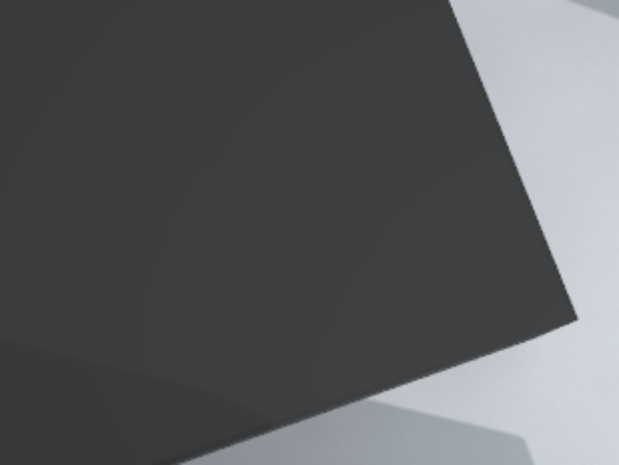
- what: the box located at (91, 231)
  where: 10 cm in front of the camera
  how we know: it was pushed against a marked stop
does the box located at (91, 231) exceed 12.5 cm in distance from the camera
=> No
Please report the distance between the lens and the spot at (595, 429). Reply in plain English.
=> Depth: 12.6 cm.
